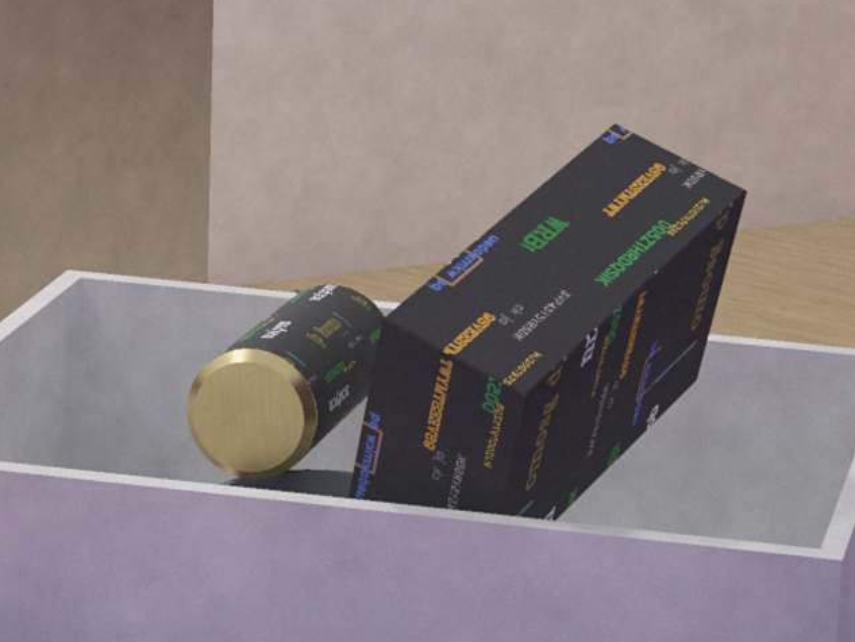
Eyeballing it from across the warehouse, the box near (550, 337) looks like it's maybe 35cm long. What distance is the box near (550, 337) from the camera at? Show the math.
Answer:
True size ~ 18.9 cm
Endpoints: (385, 502), (718, 175)
Size in the image = sqrt((718 - 385)**2 + (502 - 175)**2) = 467 px
Focal length ~ 3400 px
Distance from the camera = focal length * true size / size in the image = 3400 * 18.9 / 467 = 137.6 cm
